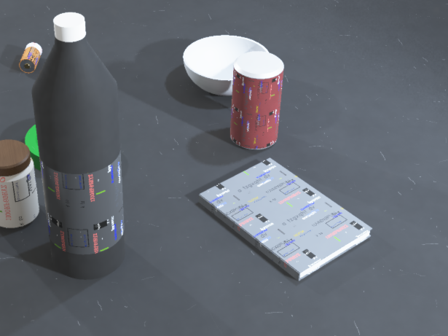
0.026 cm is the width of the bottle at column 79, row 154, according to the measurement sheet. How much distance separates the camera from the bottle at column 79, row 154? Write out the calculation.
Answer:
0.026 cm can't be right, so I'll go by the picture.
True size ≈ 8.5 cm
Edge pixels: (39, 150), (119, 141)
Apparent size = √((119 − 39)² + (150 − 141)²) = 81 px
Focal length ≈ 870 px
Depth = focal length × true size ÷ apparent size = 870 × 8.5 ÷ 81 = 91.3 cm
